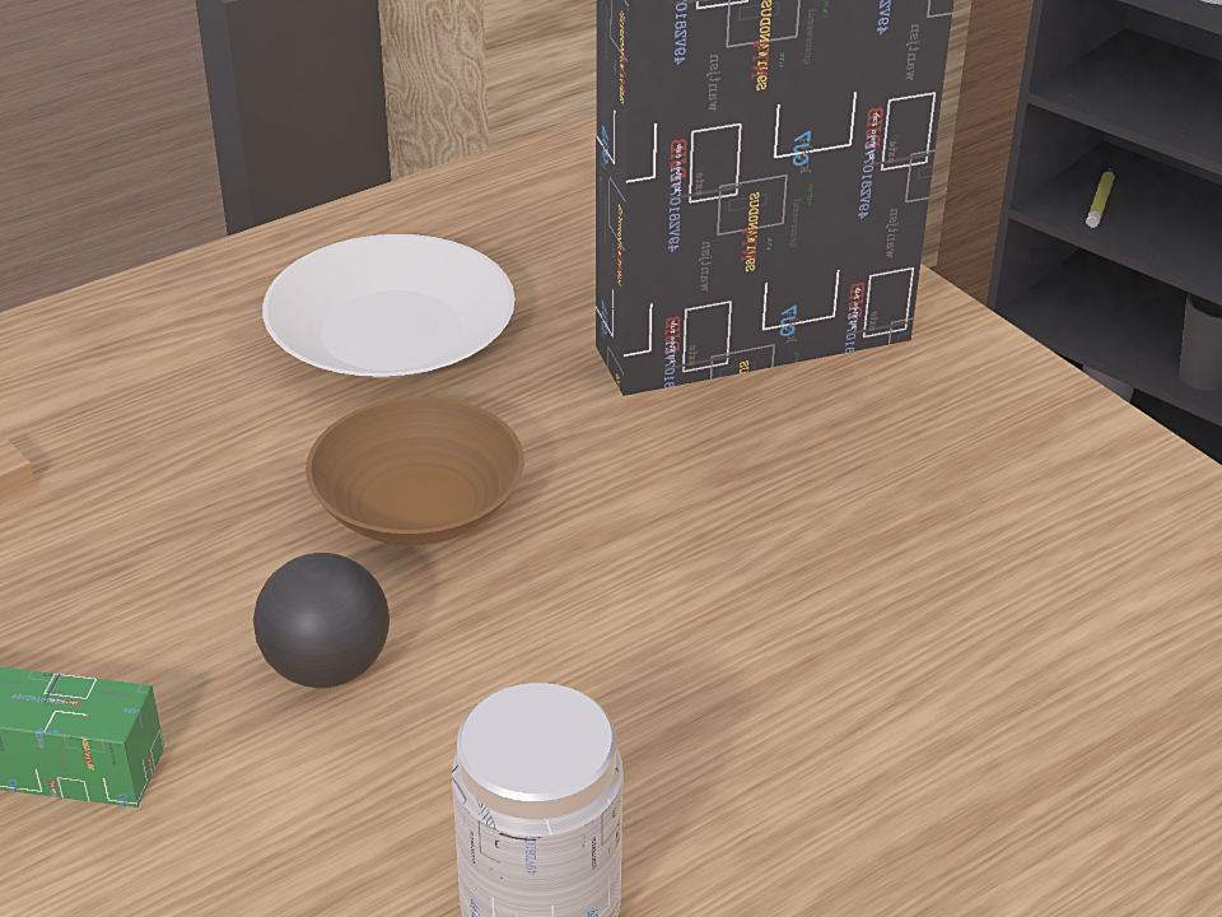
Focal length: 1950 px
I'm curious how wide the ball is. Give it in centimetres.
6.5 cm.
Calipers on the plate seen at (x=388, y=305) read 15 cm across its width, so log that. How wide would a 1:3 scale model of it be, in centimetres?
5 cm.
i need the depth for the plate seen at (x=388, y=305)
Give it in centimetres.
120.5 cm.
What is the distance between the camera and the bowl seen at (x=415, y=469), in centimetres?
108.1 cm.
